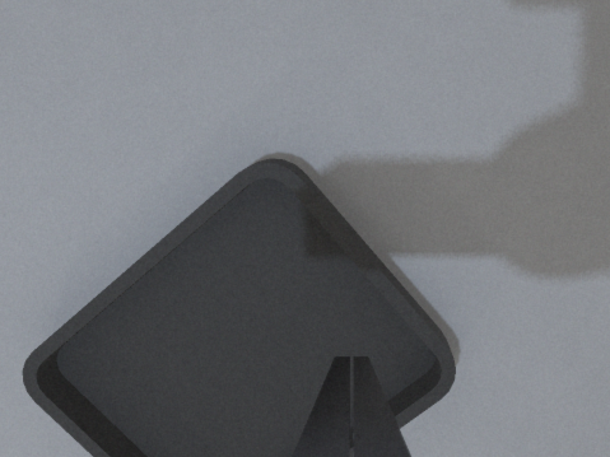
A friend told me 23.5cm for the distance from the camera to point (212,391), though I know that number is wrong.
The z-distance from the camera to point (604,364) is 24.4cm.
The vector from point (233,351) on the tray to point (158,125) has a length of 13.3cm.
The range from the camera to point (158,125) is 23.9cm.
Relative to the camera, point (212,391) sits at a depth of 27.4cm.
